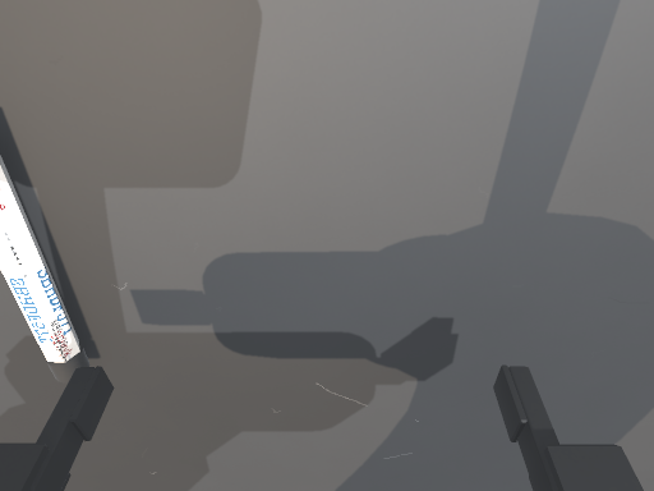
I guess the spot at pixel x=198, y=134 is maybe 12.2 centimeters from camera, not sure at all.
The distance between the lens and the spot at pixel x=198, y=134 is 10.3 centimeters.
